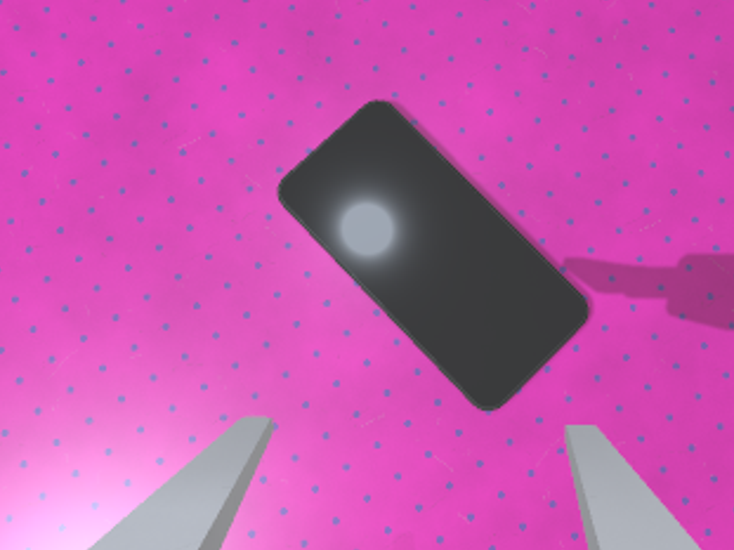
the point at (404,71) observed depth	34.4 centimetres
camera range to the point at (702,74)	32.4 centimetres
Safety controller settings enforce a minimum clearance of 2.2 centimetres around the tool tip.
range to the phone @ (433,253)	32 centimetres
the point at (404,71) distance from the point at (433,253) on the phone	10.3 centimetres
